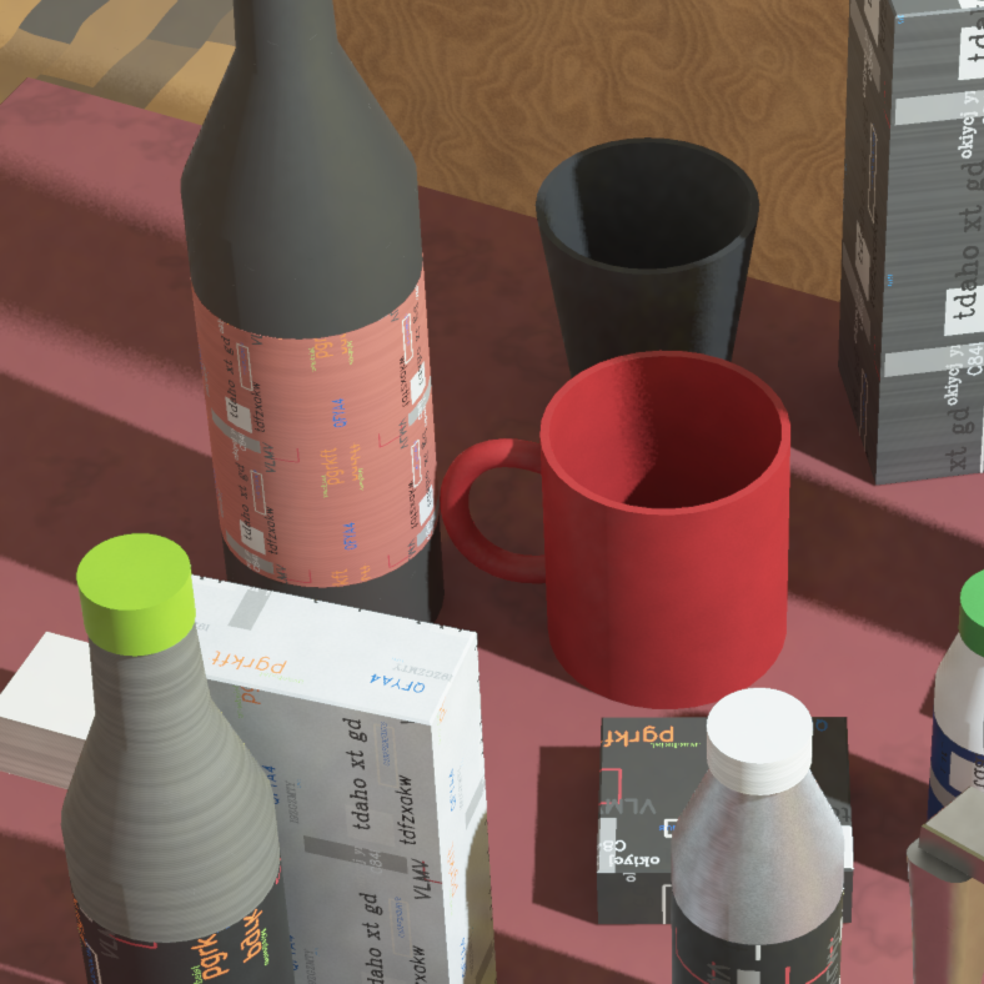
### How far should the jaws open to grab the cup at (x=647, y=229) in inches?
Probably around 2.9 inches.

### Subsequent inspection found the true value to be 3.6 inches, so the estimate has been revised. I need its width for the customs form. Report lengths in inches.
3.6 inches wide.

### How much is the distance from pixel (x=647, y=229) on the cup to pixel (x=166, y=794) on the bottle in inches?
Straight line: 20.9 inches.

